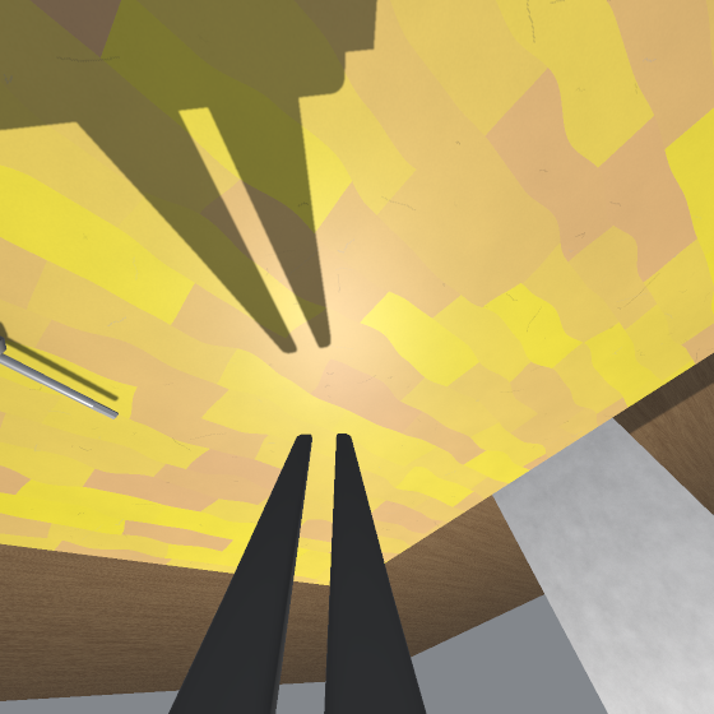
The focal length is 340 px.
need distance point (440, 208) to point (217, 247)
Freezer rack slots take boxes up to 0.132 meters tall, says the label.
roughly 0.083 meters
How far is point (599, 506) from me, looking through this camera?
Roughly 1.153 meters.
